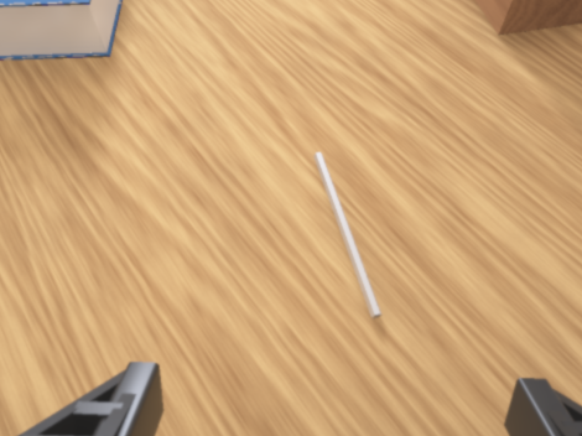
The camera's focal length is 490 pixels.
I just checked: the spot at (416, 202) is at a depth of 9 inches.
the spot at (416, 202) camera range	9 inches
